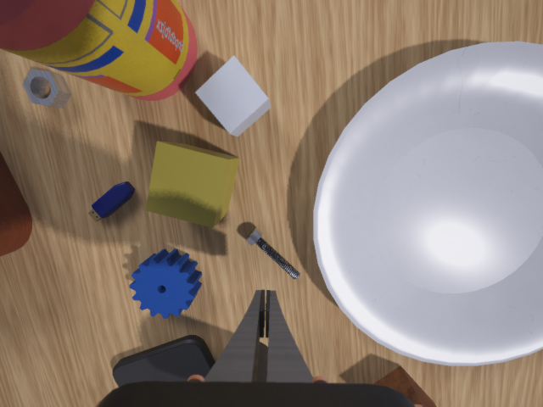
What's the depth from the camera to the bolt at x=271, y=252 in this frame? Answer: Depth: 0.173 metres.
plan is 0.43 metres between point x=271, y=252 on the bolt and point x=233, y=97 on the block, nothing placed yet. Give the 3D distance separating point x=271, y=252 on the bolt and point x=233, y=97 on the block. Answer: It comes to 0.095 metres.
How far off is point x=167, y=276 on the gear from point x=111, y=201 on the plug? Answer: It comes to 0.06 metres.
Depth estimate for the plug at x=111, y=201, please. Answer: 0.17 metres.
